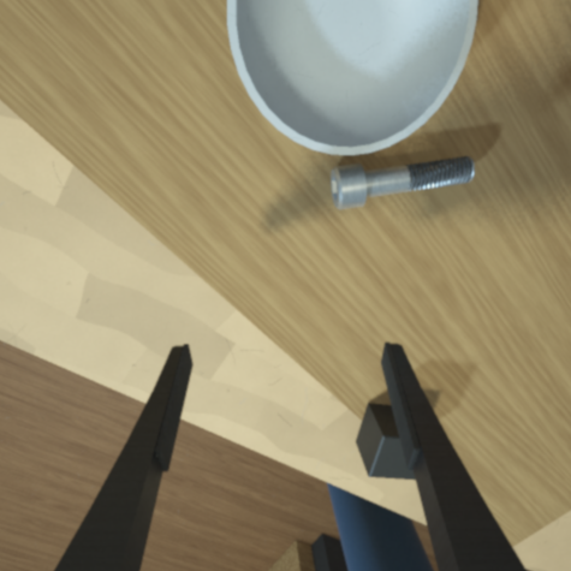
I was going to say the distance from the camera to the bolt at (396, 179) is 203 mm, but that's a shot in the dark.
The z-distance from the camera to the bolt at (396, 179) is 178 mm.
